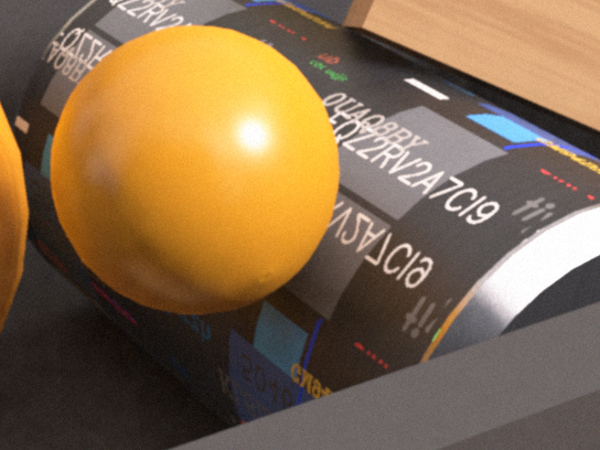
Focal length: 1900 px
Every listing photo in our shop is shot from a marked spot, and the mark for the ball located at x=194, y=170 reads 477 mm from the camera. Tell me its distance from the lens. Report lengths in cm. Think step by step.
Depth ~ 47.7 cm (from the question)
Answer: 47.7 cm
